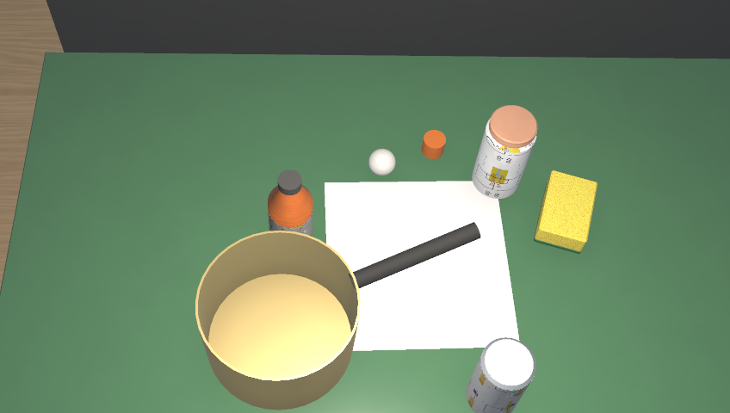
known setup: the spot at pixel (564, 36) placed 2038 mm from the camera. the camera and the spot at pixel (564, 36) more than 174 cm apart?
Yep.

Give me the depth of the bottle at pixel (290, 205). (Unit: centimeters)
146.2 cm from the camera.

